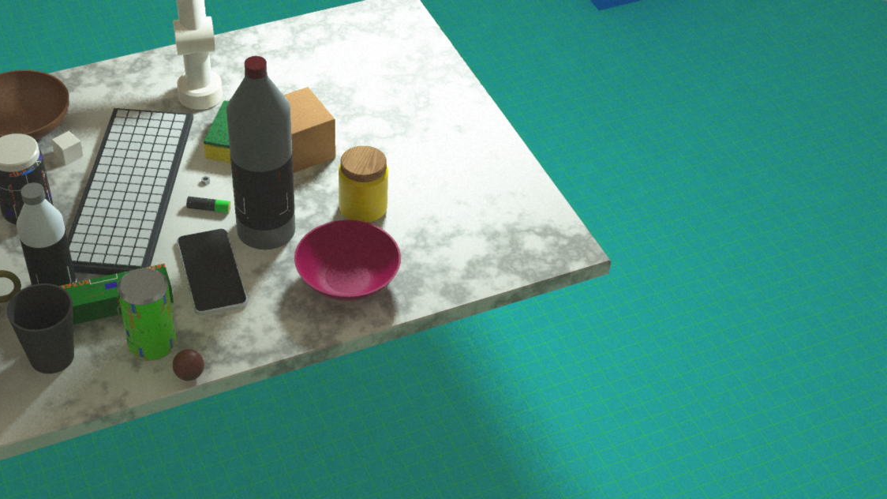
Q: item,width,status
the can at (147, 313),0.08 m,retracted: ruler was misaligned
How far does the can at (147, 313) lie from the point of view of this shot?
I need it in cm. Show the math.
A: True size: about 6.4 cm
Edge pixels: (123, 318), (171, 310)
Size in pixels = sqrt((171 - 123)^2 + (318 - 310)^2) = 49 px
Focal length: about 1350 px
Depth = focal length * true size / size in pixels = 1350 * 6.4 / 49 = 176.3 cm
